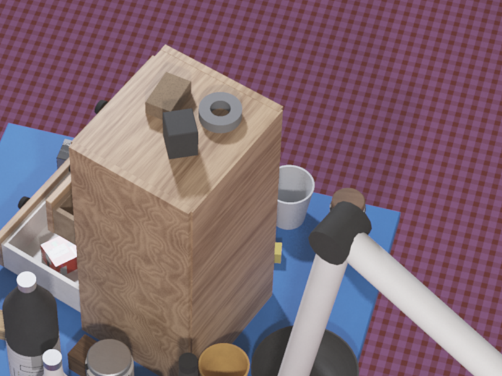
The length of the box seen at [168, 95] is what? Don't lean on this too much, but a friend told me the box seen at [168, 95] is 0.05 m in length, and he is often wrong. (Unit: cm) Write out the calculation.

Distance from the camera: about 320.8 cm
Endpoints: (155, 116), (181, 78)
Size in the image = sqrt((181 - 155)^2 + (116 - 78)^2) = 46 px
Focal length: about 2080 px
Physical size = distance from the camera * size in the image / focal length = 320.8 * 46 / 2080 = 7.1 cm
